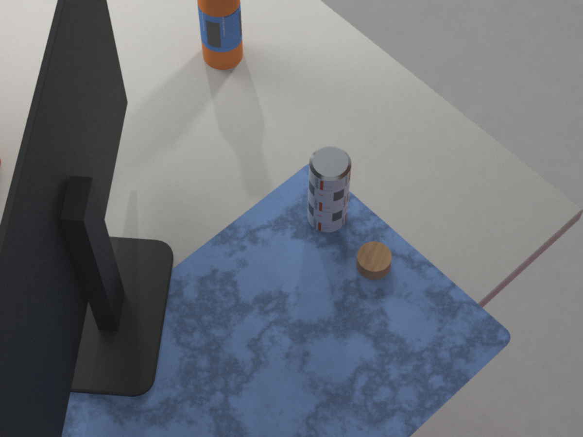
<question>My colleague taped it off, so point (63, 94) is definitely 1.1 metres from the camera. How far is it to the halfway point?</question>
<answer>0.55 metres</answer>
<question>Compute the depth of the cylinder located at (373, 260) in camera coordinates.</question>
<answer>1.38 metres</answer>
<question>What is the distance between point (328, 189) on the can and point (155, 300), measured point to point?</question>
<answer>0.26 metres</answer>
